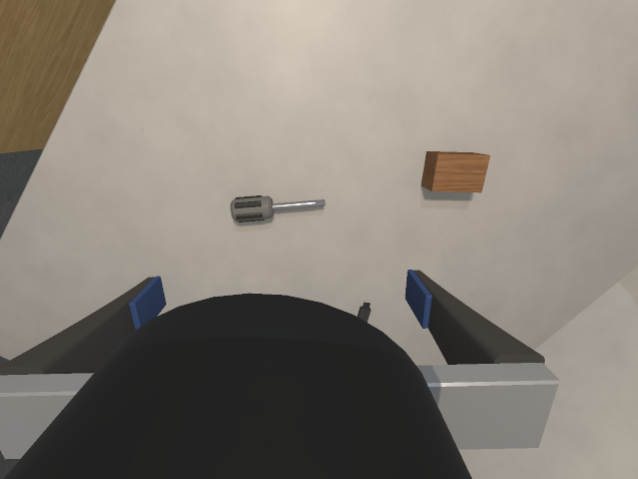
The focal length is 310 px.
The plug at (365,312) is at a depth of 373 mm.
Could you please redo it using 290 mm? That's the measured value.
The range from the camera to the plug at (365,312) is 290 mm.
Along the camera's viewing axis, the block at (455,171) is 231 mm out.
